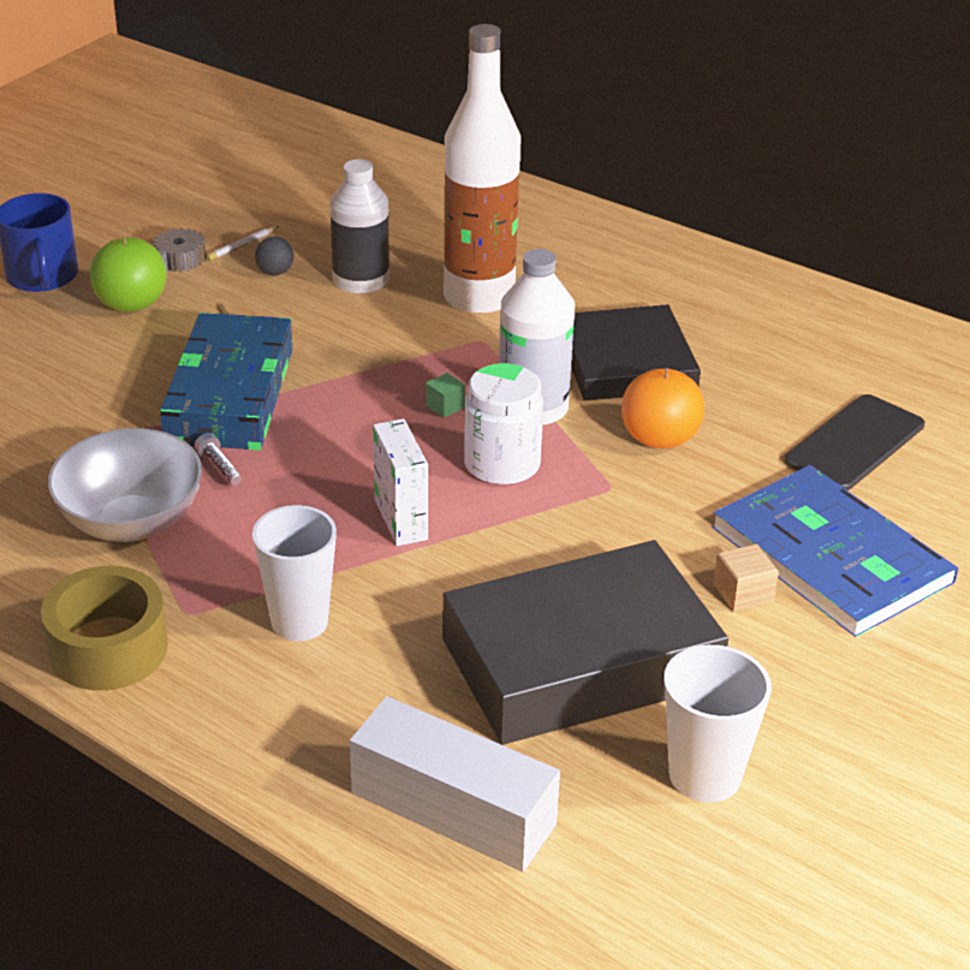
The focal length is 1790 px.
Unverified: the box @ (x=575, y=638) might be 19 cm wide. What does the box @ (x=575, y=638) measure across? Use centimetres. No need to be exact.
14

